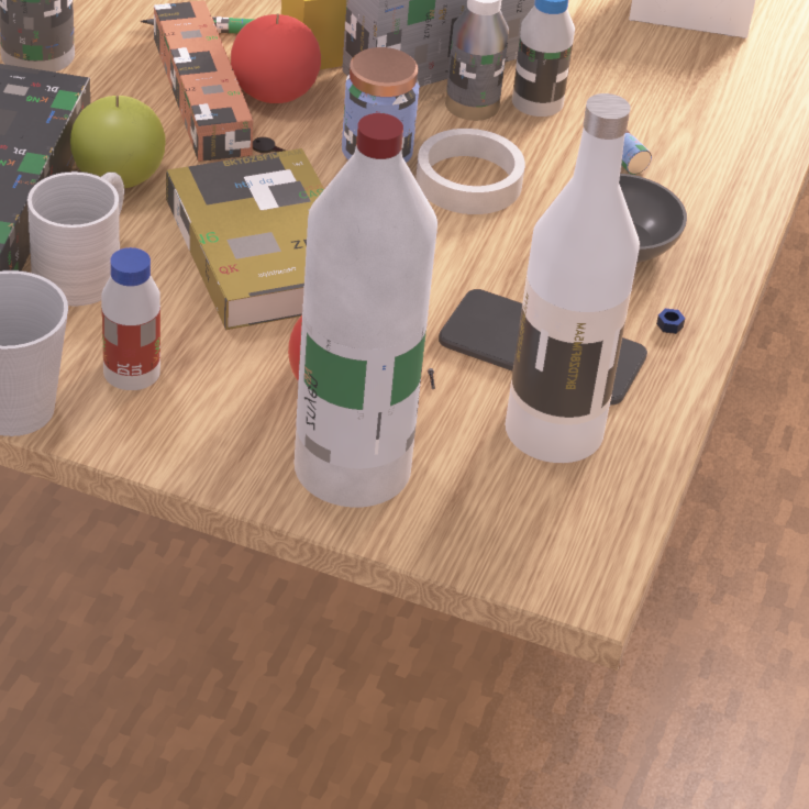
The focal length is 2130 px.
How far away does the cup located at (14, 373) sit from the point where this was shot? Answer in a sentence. Its depth is about 5.1 ft.
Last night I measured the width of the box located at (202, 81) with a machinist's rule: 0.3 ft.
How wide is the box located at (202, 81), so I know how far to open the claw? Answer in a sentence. The answer is 0.3 ft.
